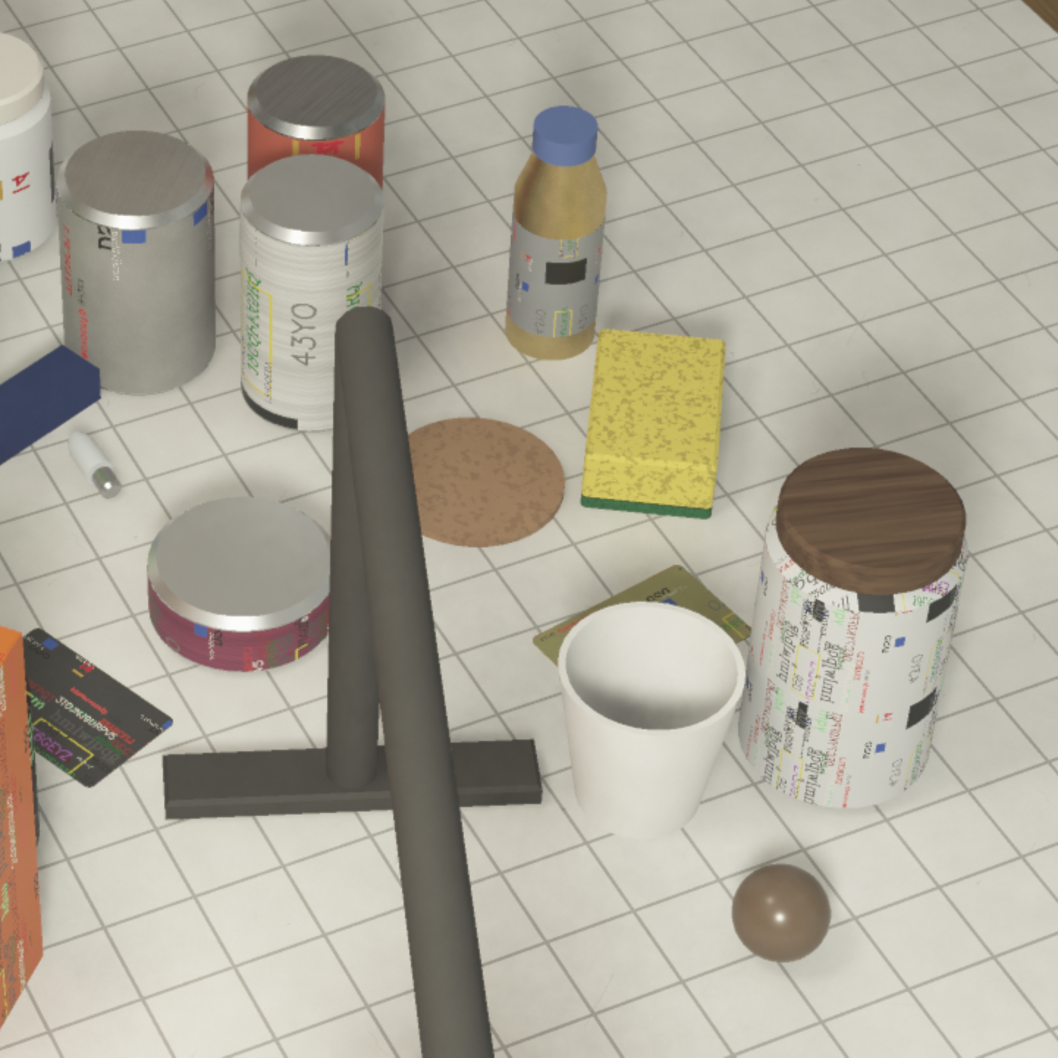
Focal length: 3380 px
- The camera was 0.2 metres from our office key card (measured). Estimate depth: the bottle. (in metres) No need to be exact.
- Estimated at 1.6 metres.
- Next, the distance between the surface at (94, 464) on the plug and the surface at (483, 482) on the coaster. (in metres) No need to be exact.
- 0.2 metres
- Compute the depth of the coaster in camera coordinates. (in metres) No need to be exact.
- Roughly 1.6 metres from the viewpoint.
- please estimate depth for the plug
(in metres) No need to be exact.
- It's about 1.6 metres away.
